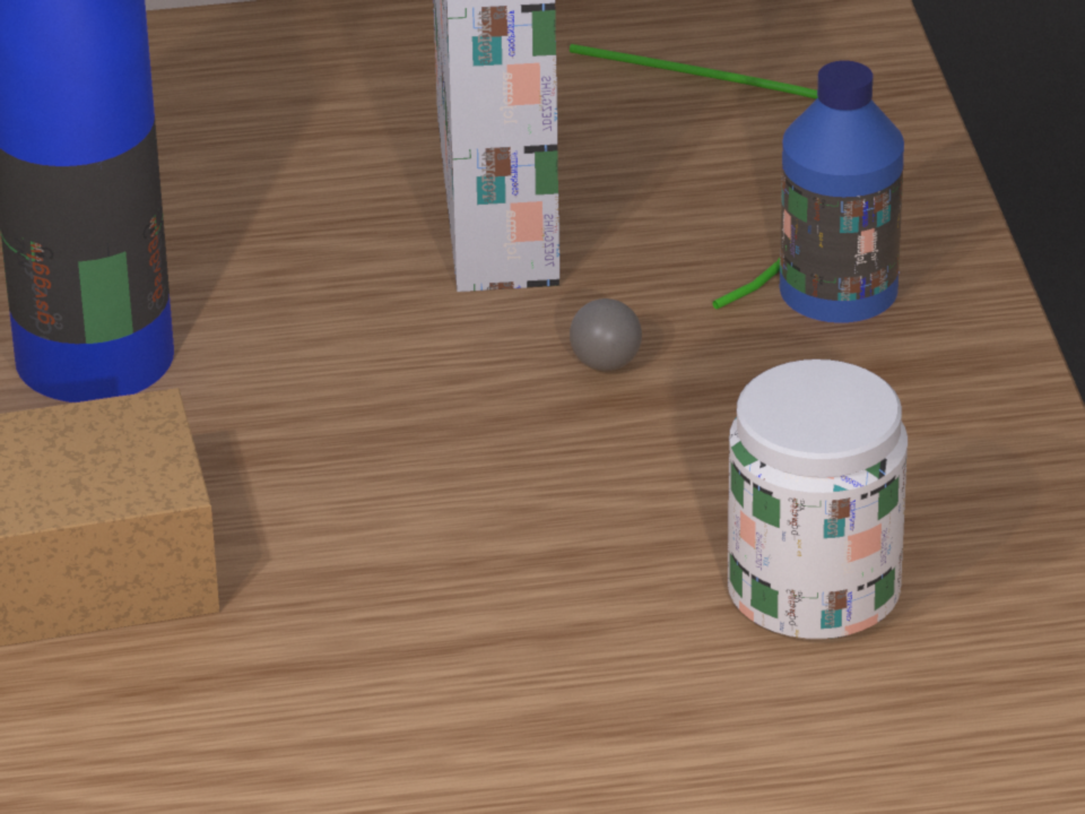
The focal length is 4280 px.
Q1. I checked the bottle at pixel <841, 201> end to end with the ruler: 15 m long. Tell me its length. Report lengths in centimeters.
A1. I think there's been a mix-up: it looks like 15 centimetres, not 15 m.

